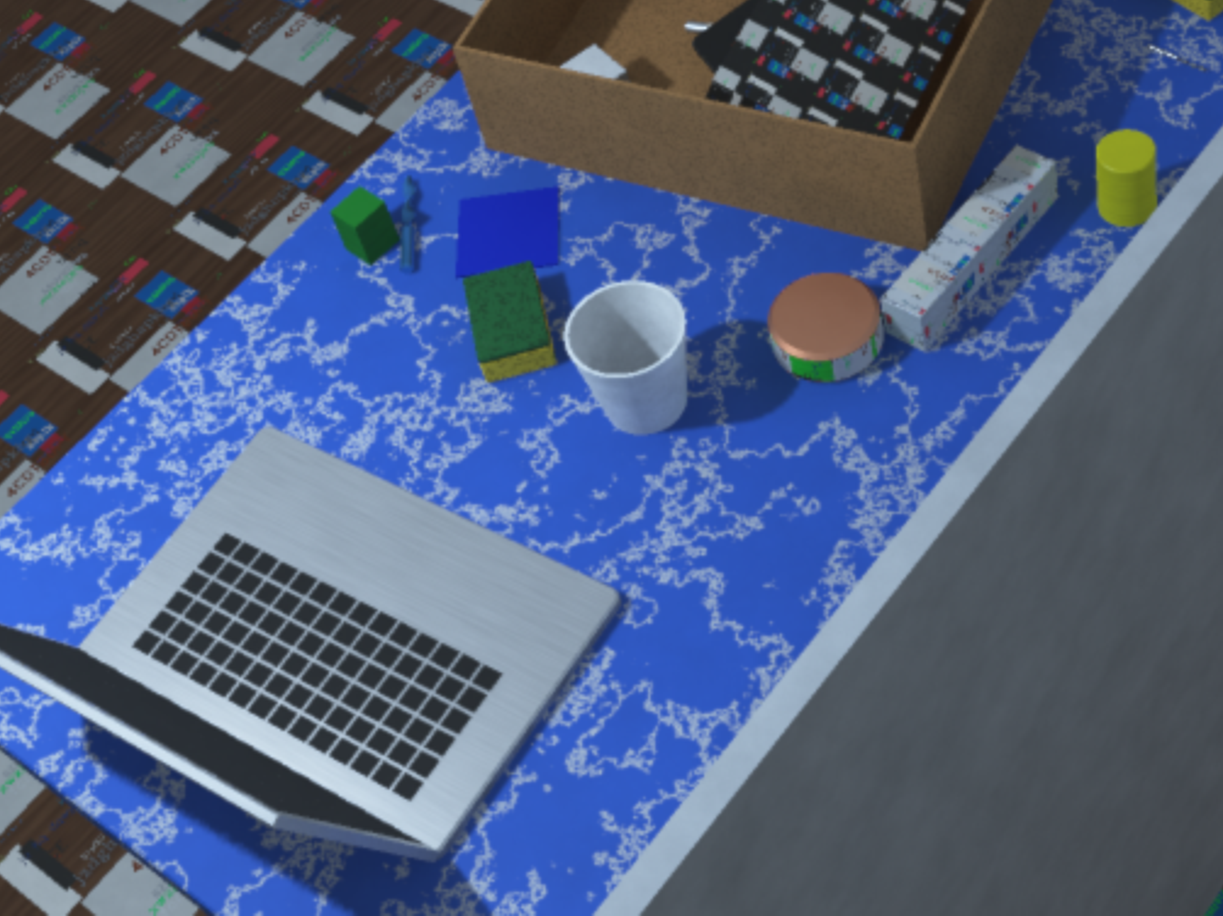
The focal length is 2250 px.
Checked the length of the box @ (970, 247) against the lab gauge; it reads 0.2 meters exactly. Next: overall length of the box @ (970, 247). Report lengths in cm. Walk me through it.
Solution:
Physical size ~ 20.0 cm (your figure)
No estimate is needed, so the answer is 20.0 cm.
